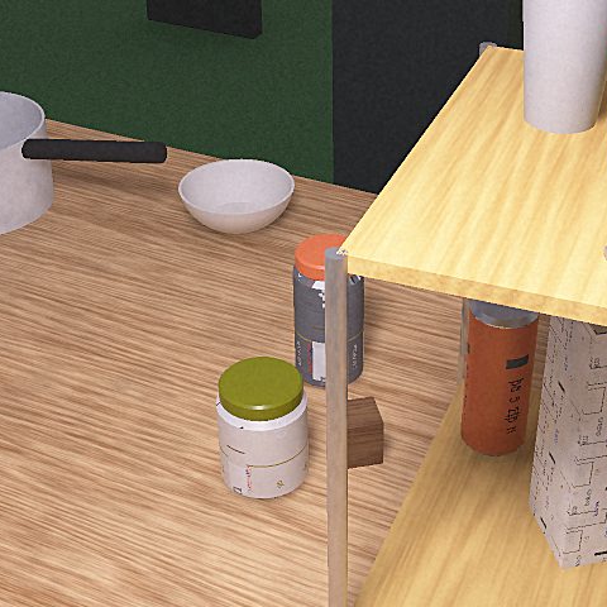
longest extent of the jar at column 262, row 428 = 11 centimeters
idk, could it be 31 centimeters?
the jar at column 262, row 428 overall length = 11 centimeters
